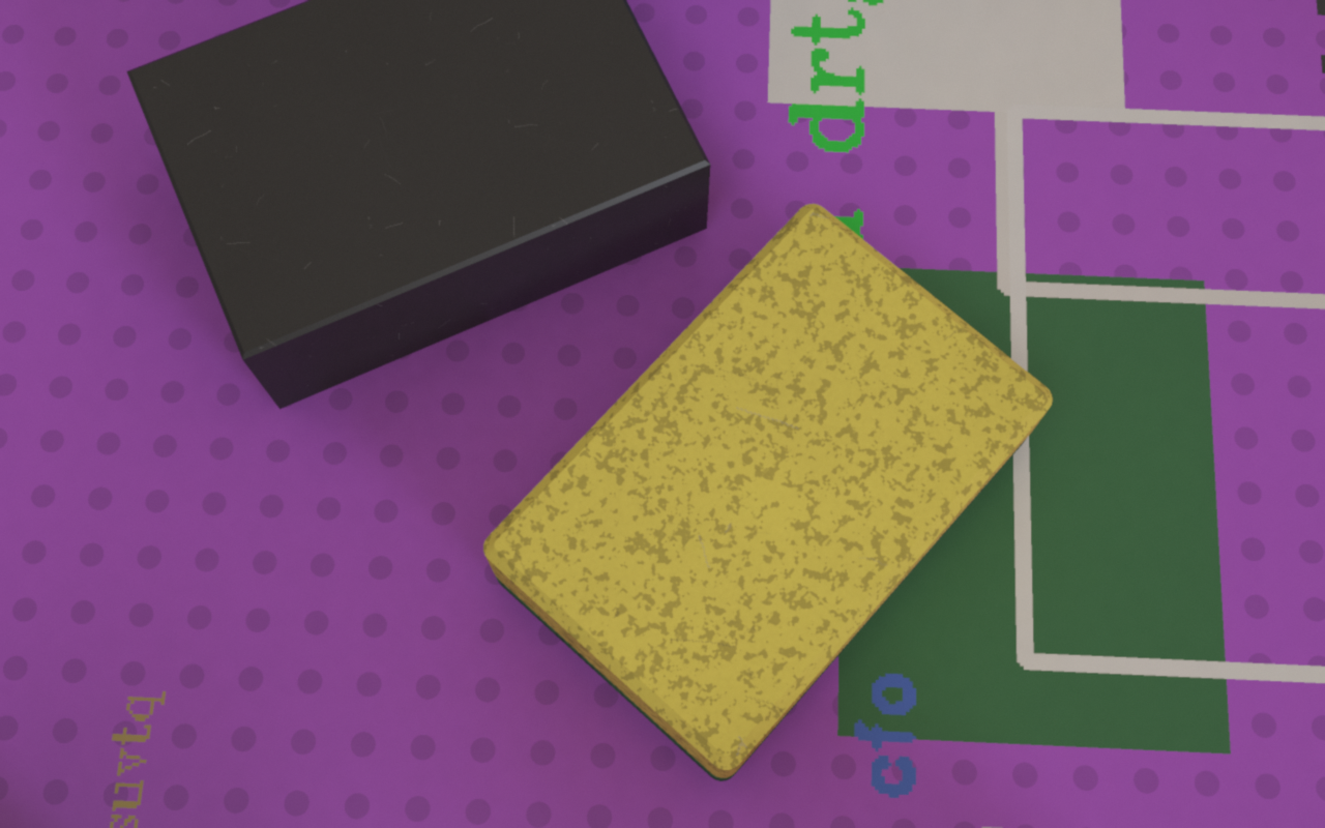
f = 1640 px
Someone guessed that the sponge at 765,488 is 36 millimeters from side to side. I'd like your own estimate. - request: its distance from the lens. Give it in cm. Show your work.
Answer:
Real span: about 5.6 cm
Edges: (646, 371), (890, 593)
Span in pixels = sqrt((890 - 646)^2 + (593 - 371)^2) = 330 px
Depth = focal length * real span / span in pixels = 1640 * 5.6 / 330 = 27.8 cm
